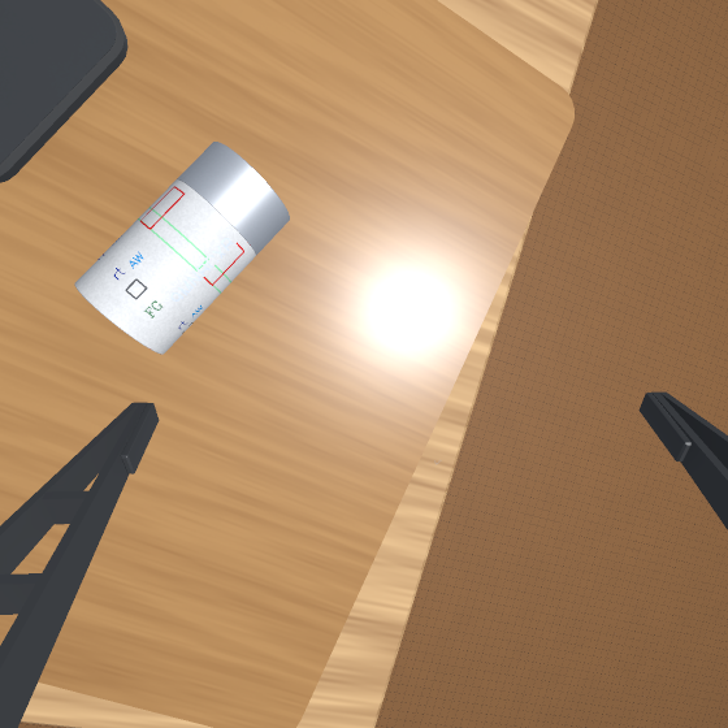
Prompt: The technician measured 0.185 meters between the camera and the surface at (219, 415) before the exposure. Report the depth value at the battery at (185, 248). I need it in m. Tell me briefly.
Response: 0.147 meters from the camera.

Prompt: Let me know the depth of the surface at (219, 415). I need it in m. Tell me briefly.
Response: 0.185 meters from the camera.

